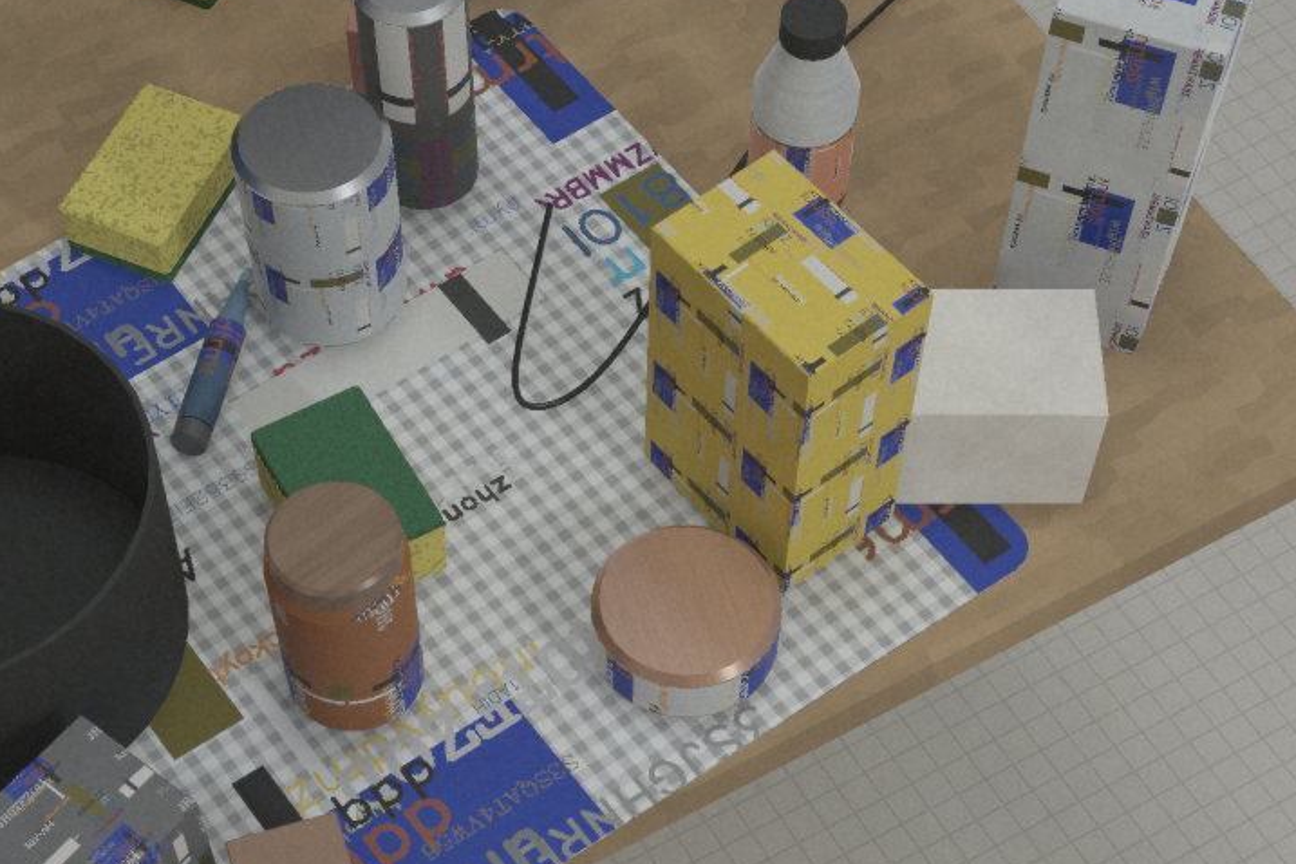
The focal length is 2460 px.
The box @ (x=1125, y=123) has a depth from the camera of 106.6 centimeters.
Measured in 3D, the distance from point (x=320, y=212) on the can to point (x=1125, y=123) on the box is 35.7 centimeters.
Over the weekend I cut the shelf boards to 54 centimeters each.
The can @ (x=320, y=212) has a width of 7.1 centimeters.
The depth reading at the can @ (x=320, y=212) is 111.2 centimeters.
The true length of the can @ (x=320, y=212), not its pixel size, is 12.4 centimeters.
